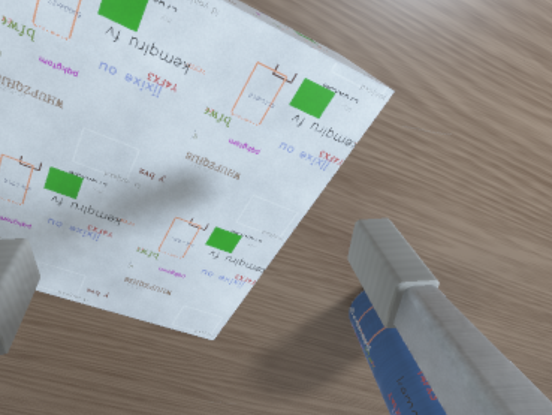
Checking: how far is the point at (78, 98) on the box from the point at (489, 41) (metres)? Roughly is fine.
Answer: 0.23
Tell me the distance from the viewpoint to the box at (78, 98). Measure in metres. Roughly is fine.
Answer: 0.14
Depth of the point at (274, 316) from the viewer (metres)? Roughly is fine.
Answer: 0.34
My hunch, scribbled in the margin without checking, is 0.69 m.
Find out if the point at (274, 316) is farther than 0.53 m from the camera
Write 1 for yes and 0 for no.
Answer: 0
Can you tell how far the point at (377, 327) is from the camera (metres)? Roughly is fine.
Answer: 0.31
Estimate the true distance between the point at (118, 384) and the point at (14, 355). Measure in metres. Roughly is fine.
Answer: 0.1
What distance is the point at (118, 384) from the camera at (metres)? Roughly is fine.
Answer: 0.36
